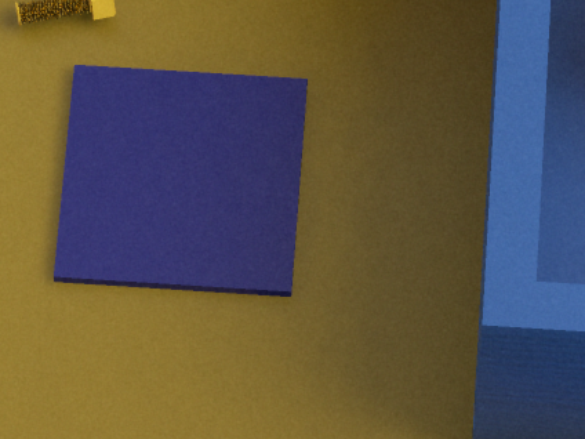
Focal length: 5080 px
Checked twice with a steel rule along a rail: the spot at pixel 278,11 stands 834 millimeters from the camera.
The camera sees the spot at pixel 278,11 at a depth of 834 millimeters.
